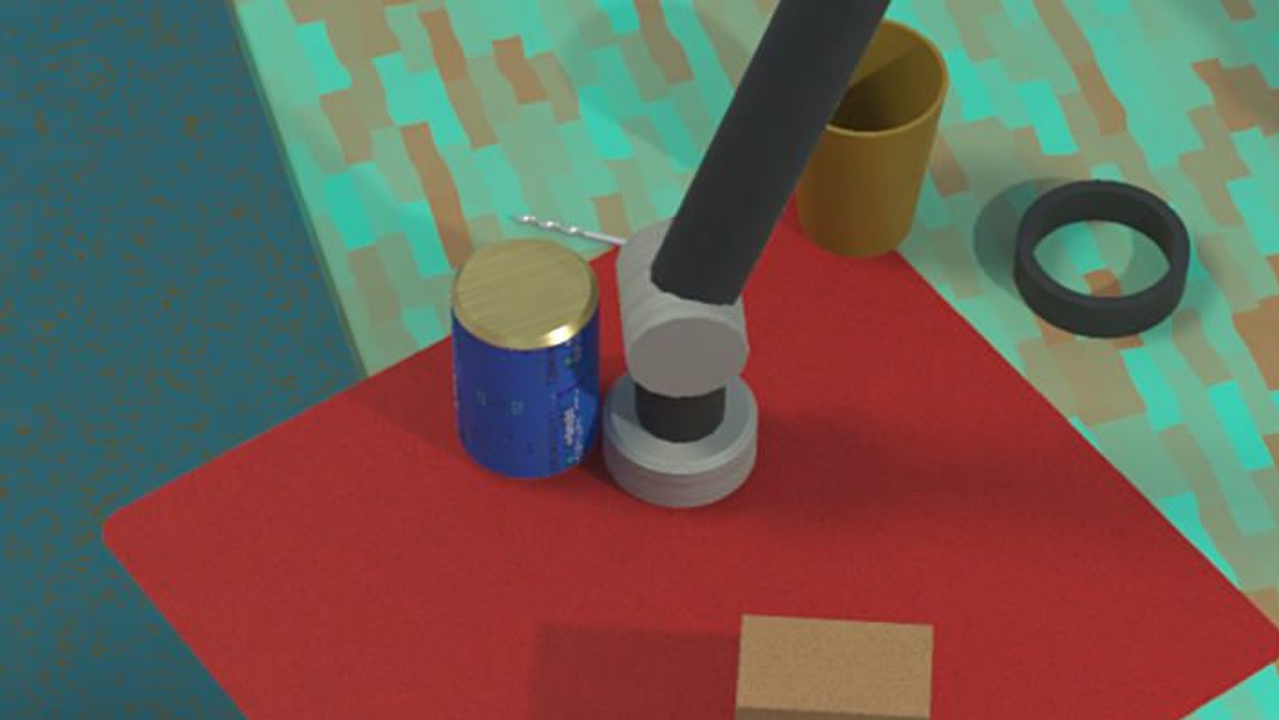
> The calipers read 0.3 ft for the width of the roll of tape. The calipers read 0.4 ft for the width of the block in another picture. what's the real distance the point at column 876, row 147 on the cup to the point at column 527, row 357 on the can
0.7 ft
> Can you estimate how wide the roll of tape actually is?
0.3 ft
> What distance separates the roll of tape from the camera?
7.4 ft
